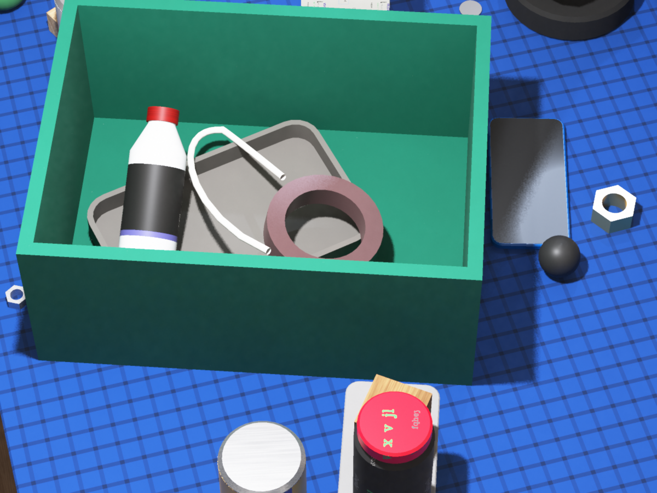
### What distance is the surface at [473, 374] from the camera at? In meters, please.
1.94 meters.

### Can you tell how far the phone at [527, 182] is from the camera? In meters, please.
2.06 meters.

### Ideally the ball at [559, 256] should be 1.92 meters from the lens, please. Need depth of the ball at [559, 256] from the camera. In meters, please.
1.97 meters.

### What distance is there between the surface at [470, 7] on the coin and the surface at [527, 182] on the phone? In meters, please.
0.24 meters.

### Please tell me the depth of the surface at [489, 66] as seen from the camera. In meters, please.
1.93 meters.

